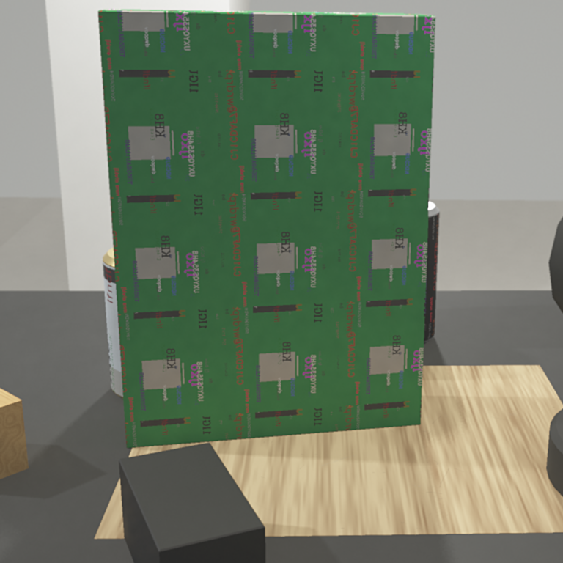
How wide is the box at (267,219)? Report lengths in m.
0.204 meters or so.
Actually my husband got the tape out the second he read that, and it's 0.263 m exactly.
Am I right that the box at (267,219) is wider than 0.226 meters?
Yes
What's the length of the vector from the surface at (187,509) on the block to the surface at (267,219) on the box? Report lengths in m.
Straight line: 0.269 meters.
